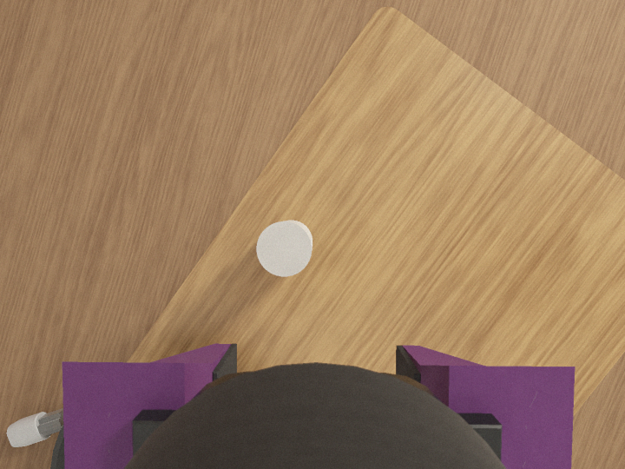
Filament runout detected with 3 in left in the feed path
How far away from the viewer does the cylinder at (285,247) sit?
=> 7 in
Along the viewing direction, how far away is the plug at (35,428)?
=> 9 in
